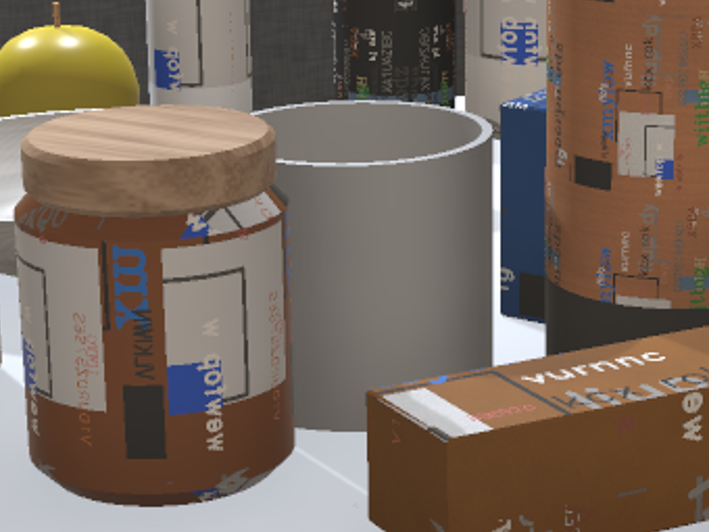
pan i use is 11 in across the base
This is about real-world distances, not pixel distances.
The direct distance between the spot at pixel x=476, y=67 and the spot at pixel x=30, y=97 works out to 8 in.
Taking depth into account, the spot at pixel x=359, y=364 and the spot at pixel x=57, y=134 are 4 in apart.
